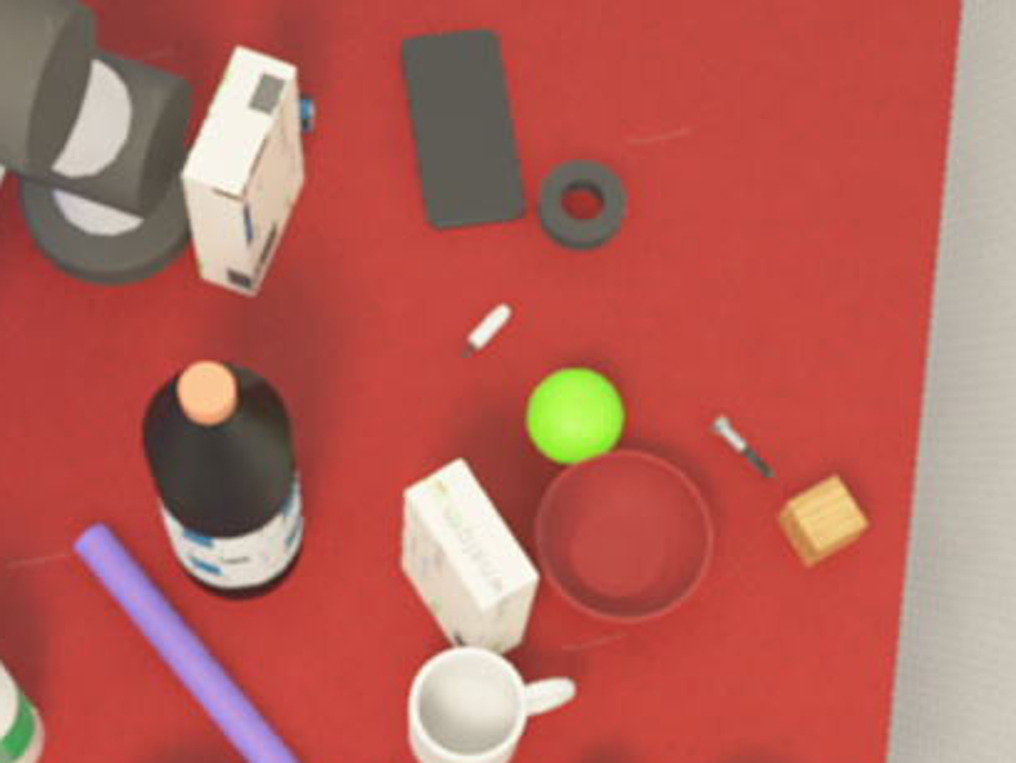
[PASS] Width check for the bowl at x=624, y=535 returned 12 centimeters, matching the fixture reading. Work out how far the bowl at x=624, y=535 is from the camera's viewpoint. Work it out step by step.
Actual span = 12.0 cm (given)
Edge pixels: (562, 474), (686, 598)
Apparent span = √((686 − 562)² + (598 − 474)²) = 175 px
Focal length ≈ 2240 px
Depth = focal length × actual span / apparent span = 2240 × 12.0 / 175 = 153.6 cm
